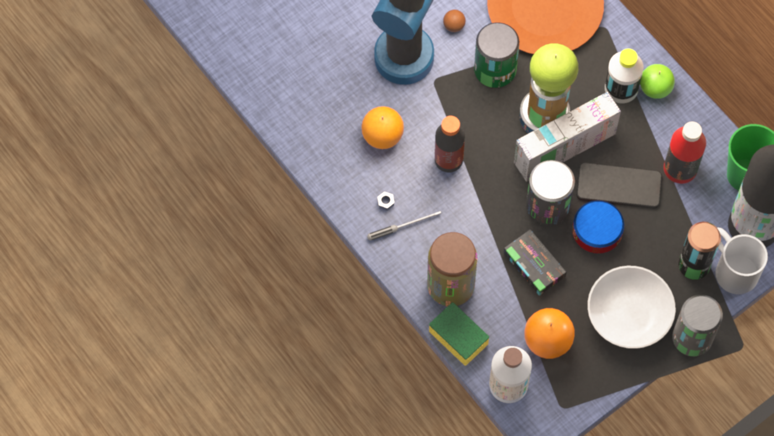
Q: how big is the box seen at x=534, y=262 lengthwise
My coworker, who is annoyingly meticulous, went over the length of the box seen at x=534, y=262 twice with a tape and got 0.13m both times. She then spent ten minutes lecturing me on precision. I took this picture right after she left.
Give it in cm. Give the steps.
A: Actual span = 13.0 cm (from the question)
Answer: 13.0 cm
